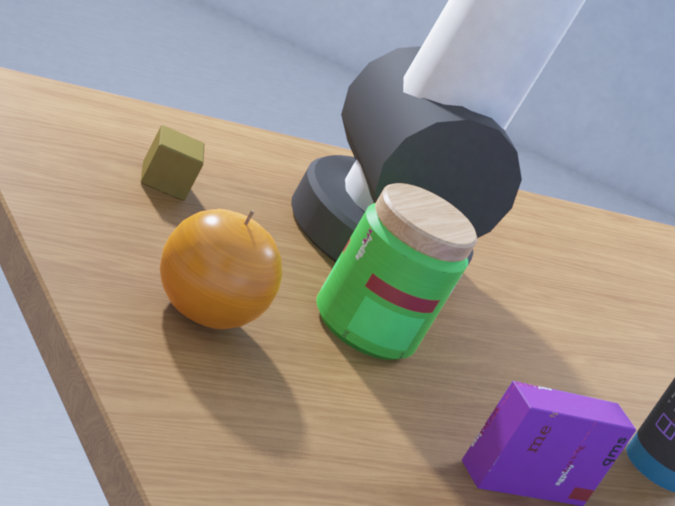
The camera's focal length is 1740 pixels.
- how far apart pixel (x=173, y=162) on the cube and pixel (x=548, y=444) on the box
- Approximately 33.1 cm
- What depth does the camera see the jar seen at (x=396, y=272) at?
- Approximately 113.2 cm
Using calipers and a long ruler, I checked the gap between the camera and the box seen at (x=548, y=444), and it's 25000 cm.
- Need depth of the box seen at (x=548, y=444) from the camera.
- That 25000 cm doesn't fit this picture. I'd estimate 108.6 cm.
